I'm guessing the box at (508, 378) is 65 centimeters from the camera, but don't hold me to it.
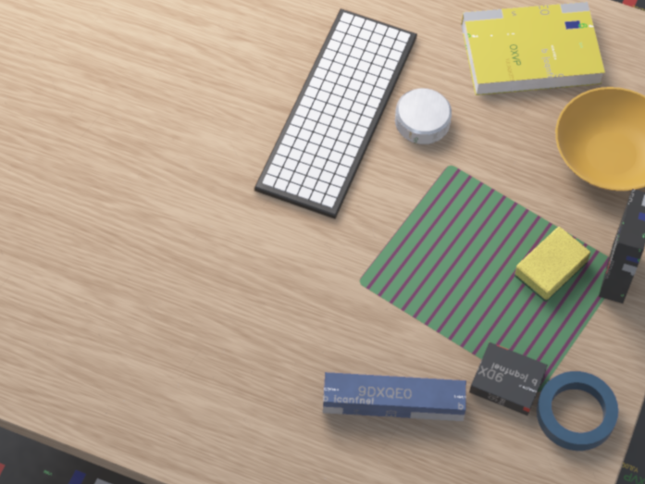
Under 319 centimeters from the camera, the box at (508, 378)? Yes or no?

yes

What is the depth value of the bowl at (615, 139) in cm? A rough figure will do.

approx. 265 centimeters

